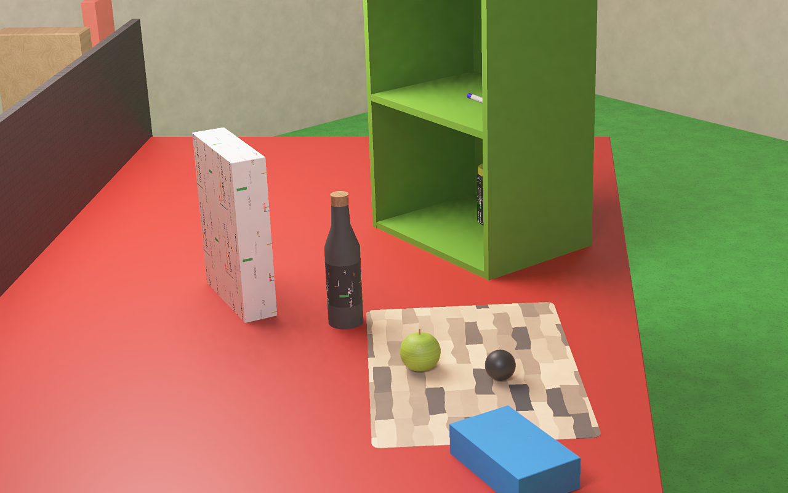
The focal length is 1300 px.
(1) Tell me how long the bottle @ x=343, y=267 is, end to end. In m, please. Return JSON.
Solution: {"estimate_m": 0.24}
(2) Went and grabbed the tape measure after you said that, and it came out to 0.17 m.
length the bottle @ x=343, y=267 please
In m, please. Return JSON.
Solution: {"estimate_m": 0.17}
